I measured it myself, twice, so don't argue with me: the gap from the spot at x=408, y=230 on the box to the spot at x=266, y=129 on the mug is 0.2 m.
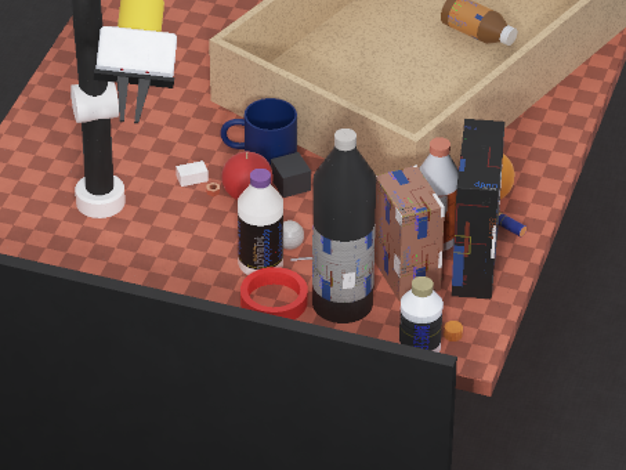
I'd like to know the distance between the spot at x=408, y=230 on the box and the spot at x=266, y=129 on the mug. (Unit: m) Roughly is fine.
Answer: 0.2
